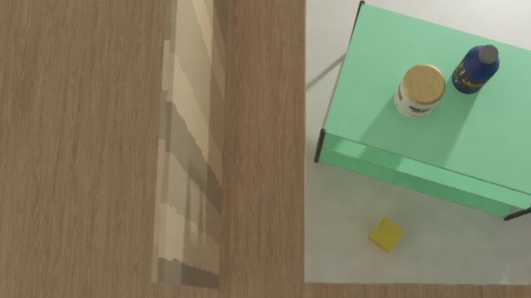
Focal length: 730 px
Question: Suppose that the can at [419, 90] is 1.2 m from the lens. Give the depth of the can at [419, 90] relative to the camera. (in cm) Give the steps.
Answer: Distance from the camera = 120.0 cm (your figure)
Answer: 120.0 cm
